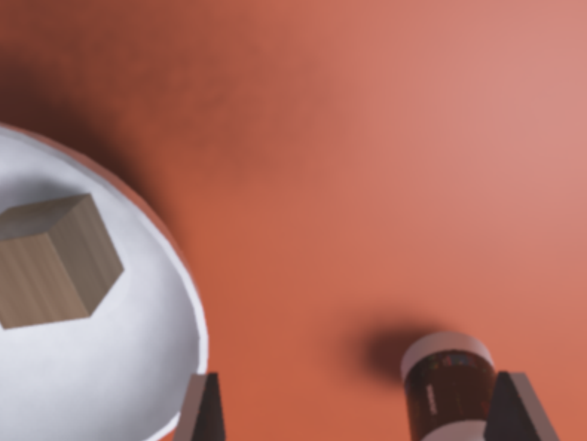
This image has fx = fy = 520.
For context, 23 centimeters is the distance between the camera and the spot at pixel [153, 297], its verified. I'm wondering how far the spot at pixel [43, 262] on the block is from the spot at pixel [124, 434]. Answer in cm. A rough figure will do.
9
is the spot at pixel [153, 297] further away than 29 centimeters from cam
Nope
